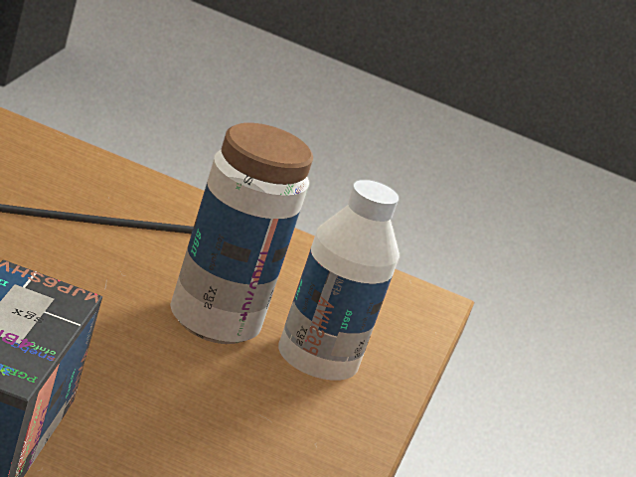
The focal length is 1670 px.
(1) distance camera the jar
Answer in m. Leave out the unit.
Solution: 1.048
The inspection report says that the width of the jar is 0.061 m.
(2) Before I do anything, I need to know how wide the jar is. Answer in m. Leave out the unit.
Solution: 0.061
